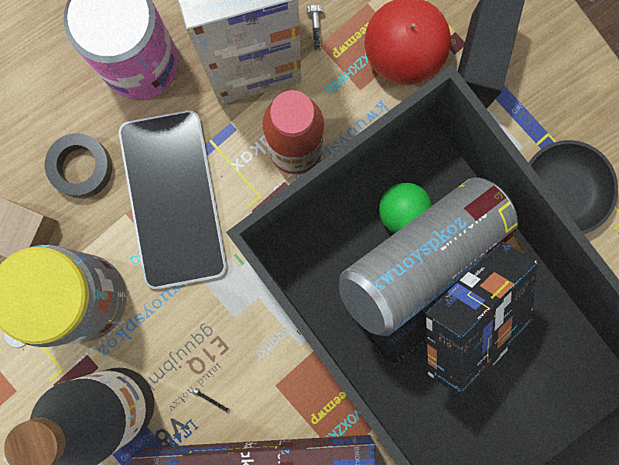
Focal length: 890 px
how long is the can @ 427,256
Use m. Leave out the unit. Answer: 0.14
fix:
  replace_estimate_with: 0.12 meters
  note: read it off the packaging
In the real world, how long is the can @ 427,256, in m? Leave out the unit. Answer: 0.12
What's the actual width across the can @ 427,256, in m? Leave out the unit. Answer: 0.044
